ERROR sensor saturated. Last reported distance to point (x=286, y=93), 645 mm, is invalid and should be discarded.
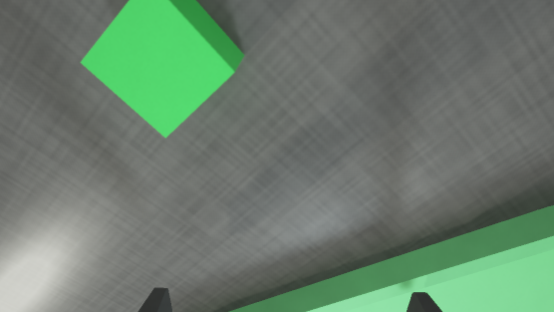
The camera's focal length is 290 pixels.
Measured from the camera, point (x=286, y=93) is 108 mm away.
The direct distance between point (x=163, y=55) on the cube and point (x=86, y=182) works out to 83 mm.
